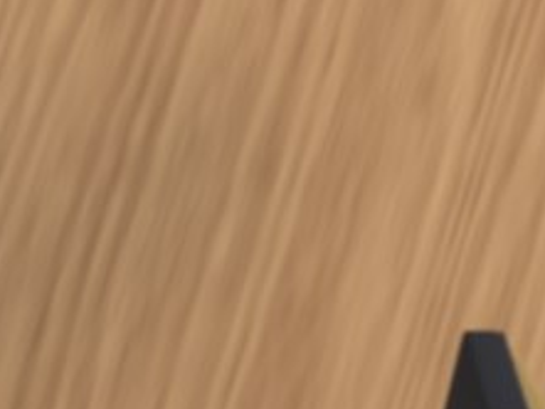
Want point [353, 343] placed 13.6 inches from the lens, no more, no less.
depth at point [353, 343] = 8.2 inches
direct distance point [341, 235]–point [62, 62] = 2.7 inches
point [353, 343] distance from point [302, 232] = 1 inch
